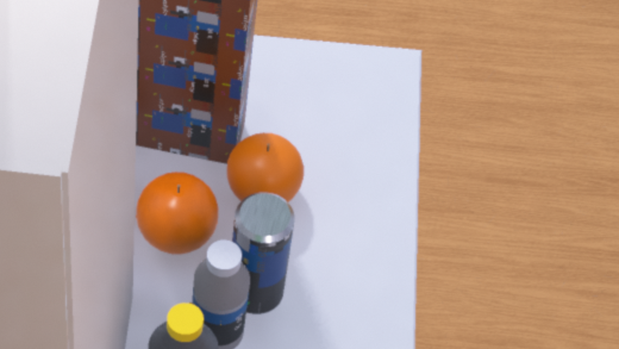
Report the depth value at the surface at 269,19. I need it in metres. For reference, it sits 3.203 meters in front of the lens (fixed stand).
3.203

